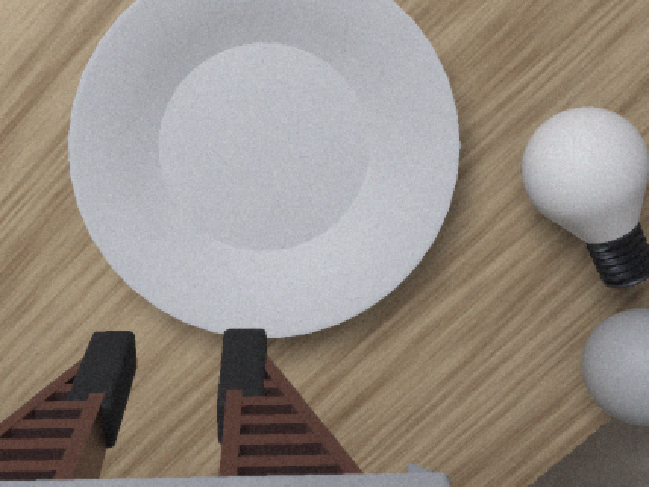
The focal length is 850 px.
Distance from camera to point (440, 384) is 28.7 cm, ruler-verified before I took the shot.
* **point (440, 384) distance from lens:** 28.7 cm
